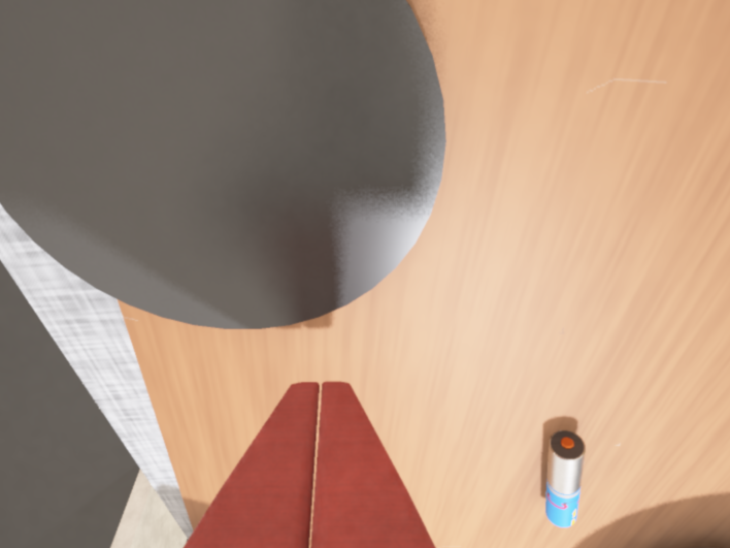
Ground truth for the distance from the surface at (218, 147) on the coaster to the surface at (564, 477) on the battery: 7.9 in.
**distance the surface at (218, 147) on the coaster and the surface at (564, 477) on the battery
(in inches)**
7.9 in

